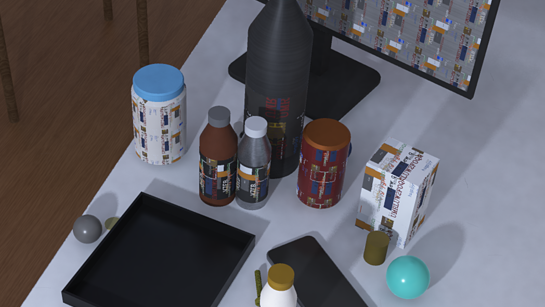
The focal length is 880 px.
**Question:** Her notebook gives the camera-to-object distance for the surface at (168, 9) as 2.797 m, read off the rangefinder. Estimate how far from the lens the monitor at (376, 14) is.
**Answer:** 1.303 m.

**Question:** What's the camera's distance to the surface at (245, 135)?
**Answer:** 1.17 m.

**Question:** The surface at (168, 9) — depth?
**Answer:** 2.797 m.

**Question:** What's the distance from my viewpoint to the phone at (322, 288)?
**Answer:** 1.139 m.

